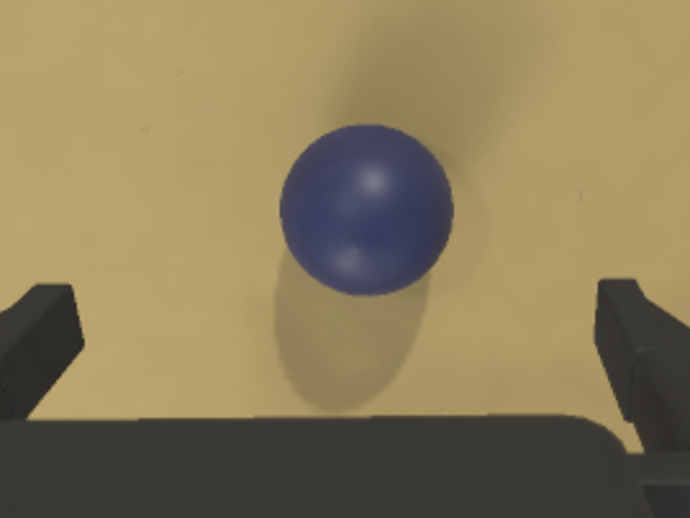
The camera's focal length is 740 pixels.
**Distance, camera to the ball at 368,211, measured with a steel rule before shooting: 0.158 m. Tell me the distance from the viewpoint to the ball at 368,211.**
You said it's 0.158 m.

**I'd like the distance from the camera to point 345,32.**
It's 0.182 m away.

